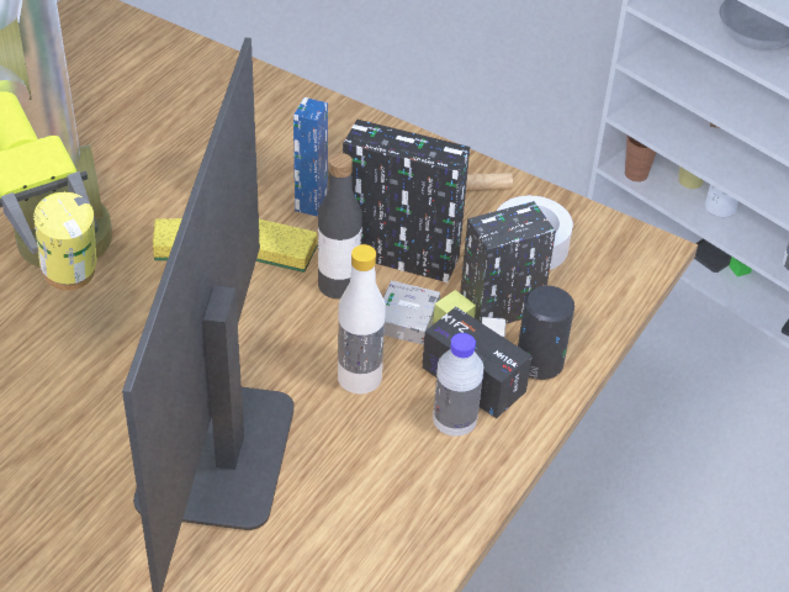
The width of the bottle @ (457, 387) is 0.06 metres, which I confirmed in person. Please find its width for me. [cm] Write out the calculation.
True span ~ 6.0 cm, as given
Answer: 6.0 cm
